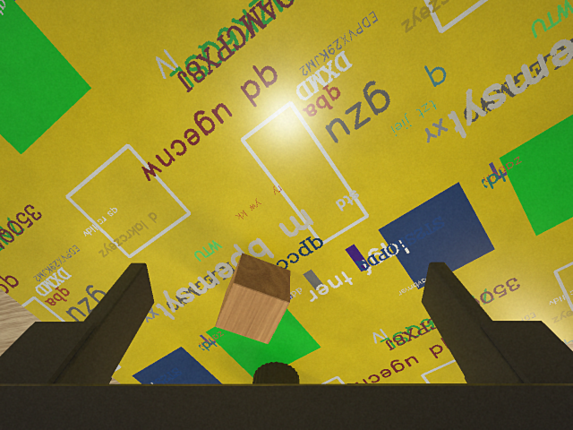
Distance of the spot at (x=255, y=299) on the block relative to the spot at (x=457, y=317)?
3.9 inches
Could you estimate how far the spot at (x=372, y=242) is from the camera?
About 7.5 inches from the camera.
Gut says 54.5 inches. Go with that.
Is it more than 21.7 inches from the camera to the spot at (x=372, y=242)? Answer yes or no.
no
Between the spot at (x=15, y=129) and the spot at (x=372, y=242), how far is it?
Estimated: 7.9 inches.
